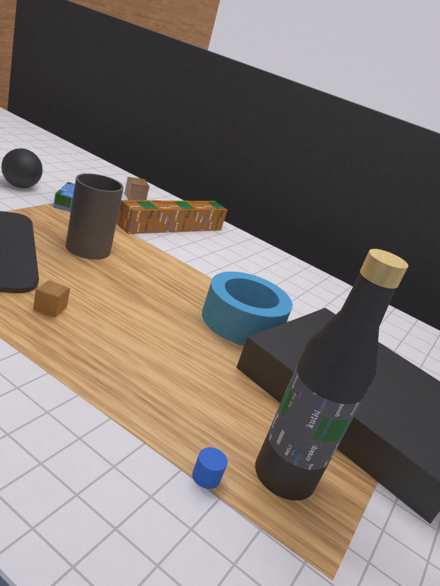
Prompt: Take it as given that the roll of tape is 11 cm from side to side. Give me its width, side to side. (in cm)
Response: 11

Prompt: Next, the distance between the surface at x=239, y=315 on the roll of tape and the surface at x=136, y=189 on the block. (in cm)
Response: 47

